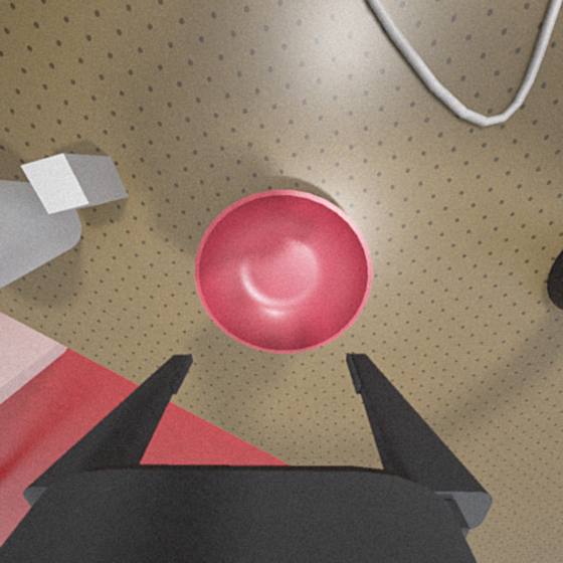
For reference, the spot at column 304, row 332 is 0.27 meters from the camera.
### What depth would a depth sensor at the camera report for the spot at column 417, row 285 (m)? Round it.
0.27

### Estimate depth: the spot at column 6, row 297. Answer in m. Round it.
0.29

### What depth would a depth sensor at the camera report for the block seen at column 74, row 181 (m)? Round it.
0.19

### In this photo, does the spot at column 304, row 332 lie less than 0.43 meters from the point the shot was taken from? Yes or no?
Yes.

